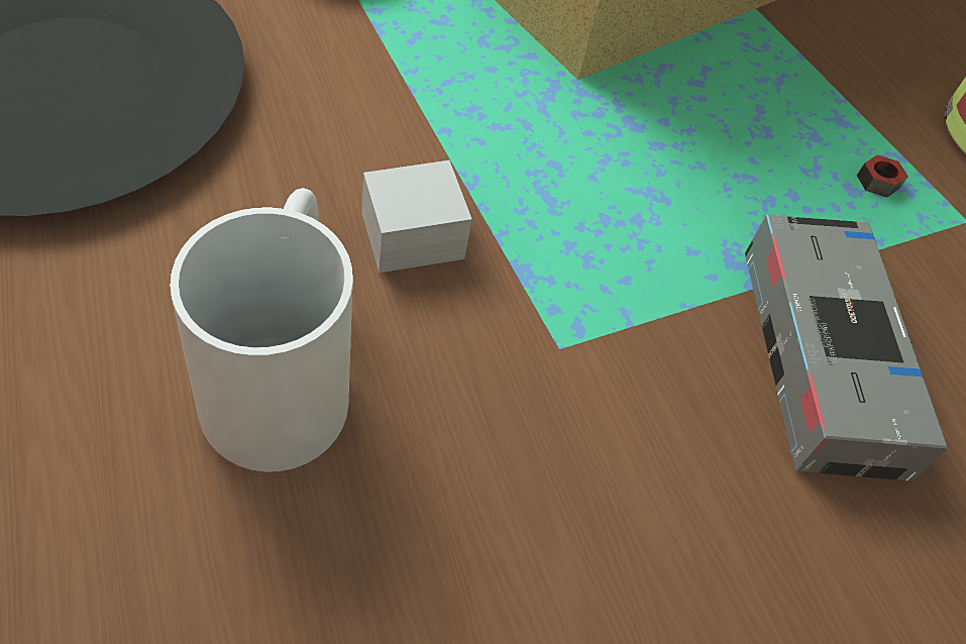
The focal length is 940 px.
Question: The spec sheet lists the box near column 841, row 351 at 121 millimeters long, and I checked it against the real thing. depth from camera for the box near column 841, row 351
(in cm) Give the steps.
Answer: True span ≈ 12.1 cm (from the question)
Edge pixels: (815, 218), (875, 478)
Span in pixels = √((875 - 815)² + (478 - 218)²) = 267 px
Depth = focal length × true span / span in pixels = 940 × 12.1 / 267 = 42.6 cm
